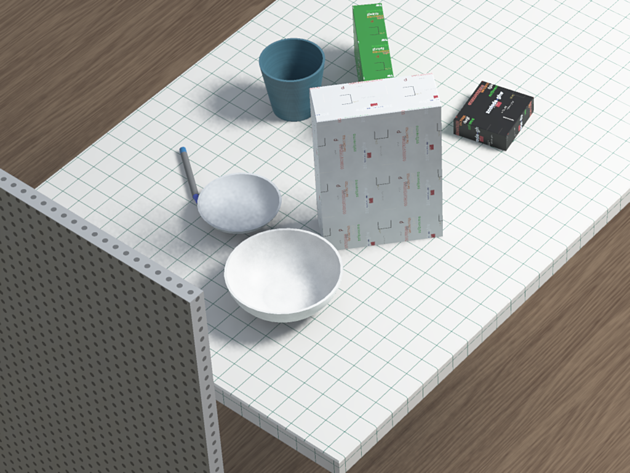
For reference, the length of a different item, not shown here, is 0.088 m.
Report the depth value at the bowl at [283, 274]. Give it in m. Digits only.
3.1
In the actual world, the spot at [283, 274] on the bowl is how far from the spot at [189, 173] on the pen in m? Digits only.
0.22
